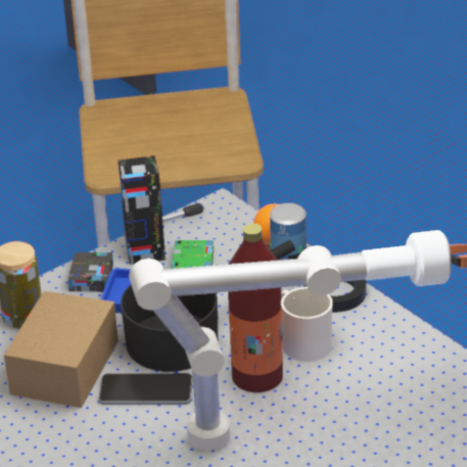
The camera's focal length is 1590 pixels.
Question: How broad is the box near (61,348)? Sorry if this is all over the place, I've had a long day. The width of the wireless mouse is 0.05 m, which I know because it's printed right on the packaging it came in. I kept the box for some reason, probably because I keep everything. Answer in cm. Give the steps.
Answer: Depth ~ 276.6 cm
Edge pixels: (13, 339), (108, 357)
Span in pixels = sqrt((108 - 13)**2 + (357 - 339)**2) = 97 px
Real span = depth * span in pixels / focal length = 276.6 * 97 / 1590 = 16.9 cm
